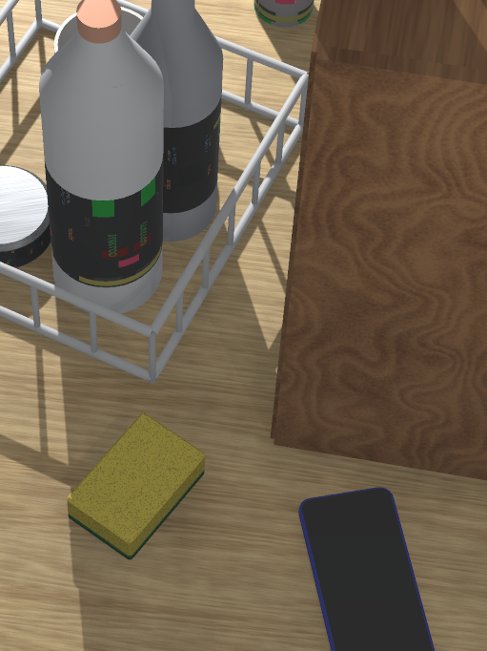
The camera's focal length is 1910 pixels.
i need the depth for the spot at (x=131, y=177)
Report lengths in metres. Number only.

1.37

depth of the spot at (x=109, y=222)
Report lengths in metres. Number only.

1.41

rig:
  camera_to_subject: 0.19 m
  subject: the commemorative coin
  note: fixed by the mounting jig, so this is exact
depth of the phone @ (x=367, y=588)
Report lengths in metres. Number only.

1.39

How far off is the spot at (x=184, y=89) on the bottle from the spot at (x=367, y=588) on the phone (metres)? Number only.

0.39

